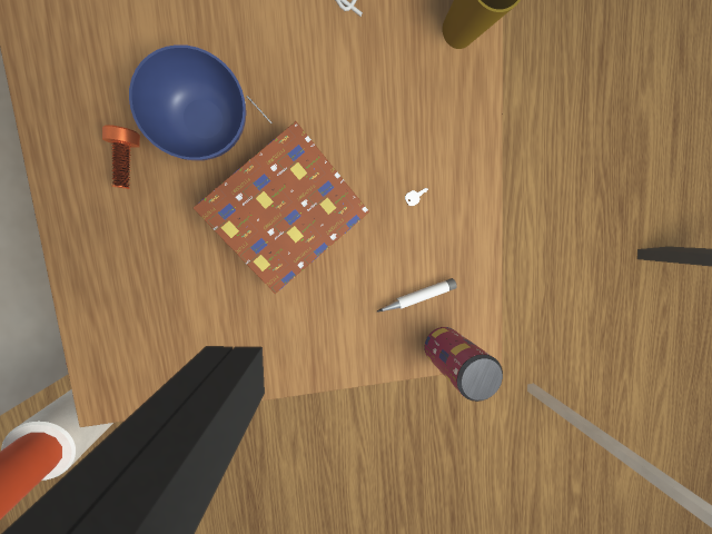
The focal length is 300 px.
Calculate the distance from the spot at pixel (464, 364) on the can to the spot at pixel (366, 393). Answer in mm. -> roughly 1059 mm
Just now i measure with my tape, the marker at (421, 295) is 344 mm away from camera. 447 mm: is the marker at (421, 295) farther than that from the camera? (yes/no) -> no
